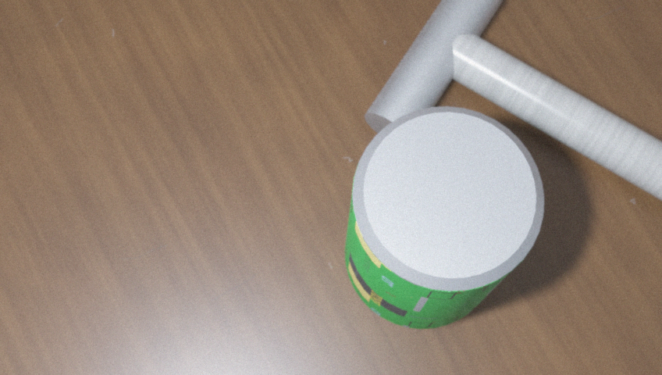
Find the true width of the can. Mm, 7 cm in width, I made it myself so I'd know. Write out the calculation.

Actual size ~ 7.0 cm (your figure)
There's nothing to calculate: the width is 7.0 cm.
